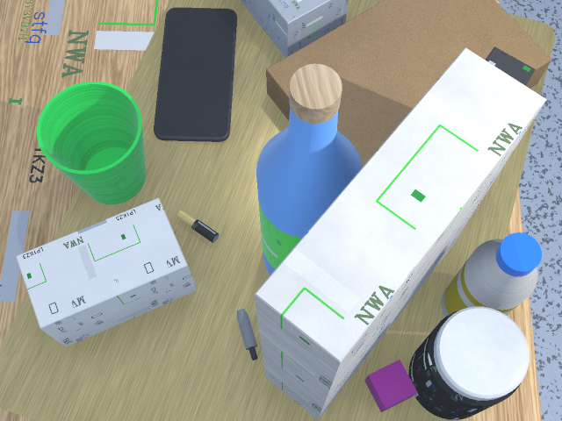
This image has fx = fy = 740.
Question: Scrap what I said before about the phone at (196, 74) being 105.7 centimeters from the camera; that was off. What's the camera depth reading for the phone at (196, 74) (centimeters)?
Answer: approximately 76.6 centimeters

